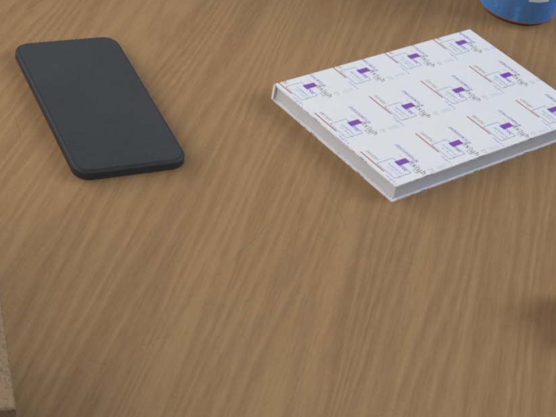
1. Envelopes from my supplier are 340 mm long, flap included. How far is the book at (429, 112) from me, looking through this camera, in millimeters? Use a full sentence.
The book at (429, 112) sits 971 mm from the camera.
